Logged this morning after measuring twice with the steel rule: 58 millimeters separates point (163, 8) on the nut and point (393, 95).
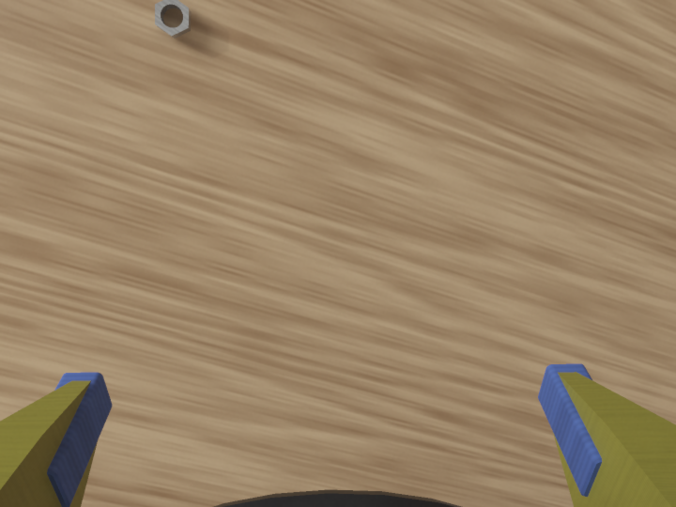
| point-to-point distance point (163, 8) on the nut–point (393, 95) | 58 millimeters |
